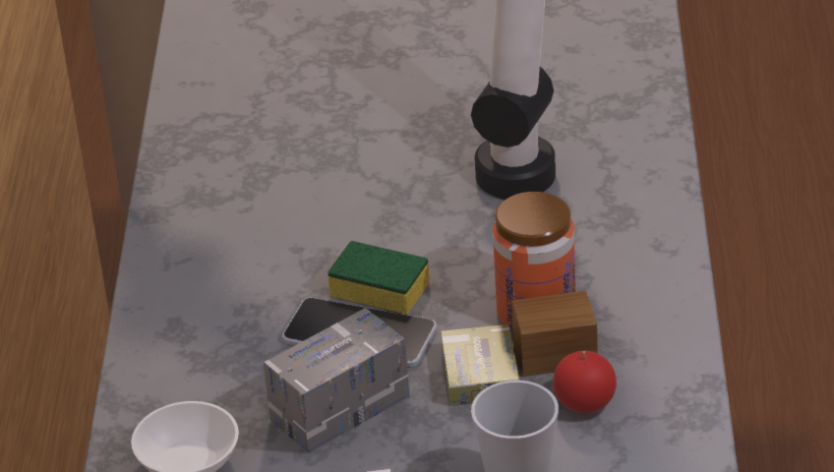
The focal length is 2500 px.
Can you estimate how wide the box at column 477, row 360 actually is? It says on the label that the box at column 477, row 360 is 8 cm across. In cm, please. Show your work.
True size: about 8.0 cm (your figure)
Answer: 8.0 cm
